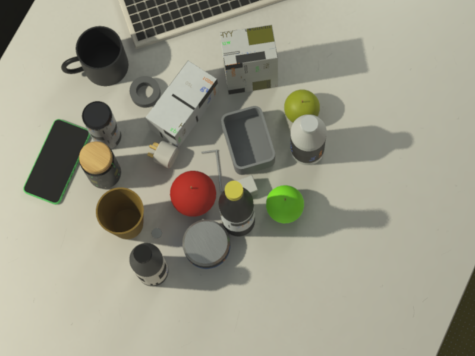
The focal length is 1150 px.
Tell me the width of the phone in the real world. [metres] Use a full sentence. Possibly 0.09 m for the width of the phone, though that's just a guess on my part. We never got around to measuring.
Edge to edge, the phone spans 0.07 m.
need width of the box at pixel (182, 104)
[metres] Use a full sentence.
For the box at pixel (182, 104), the width is 0.08 m.
